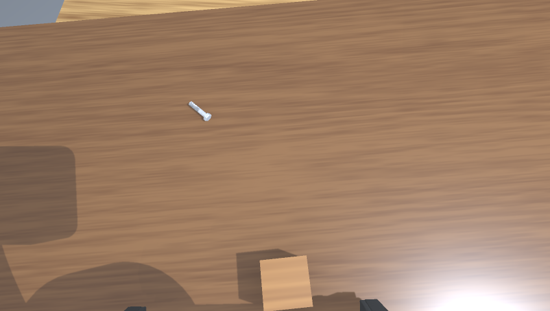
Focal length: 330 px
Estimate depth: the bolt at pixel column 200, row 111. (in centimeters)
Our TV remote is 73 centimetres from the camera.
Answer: 20.9 cm
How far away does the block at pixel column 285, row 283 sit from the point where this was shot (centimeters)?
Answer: 15.4 cm
